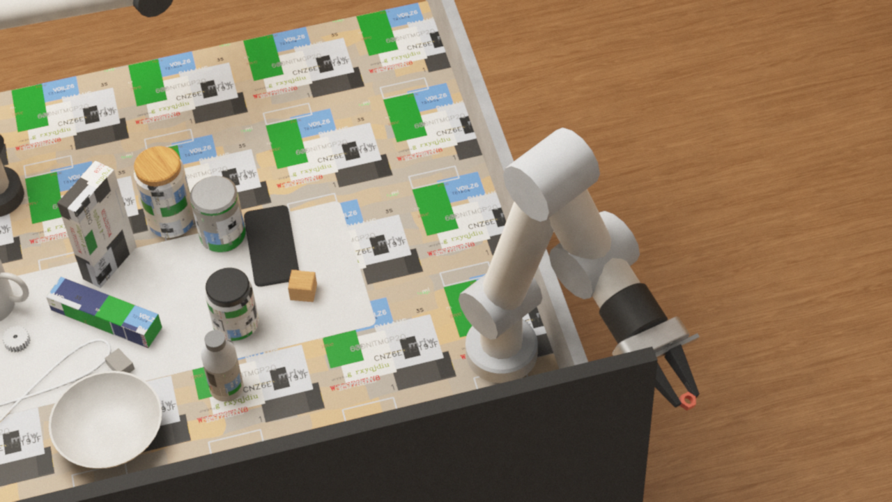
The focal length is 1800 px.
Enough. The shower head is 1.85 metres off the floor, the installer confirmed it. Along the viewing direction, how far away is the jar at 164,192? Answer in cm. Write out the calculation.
Physical size ≈ 7.6 cm
Endpoints: (140, 197), (188, 186)
Size in pixels = sqrt((188 - 140)^2 + (197 - 186)^2) = 49 px
Depth = focal length * physical size / size in pixels = 1800 * 7.6 / 49 = 279.2 cm
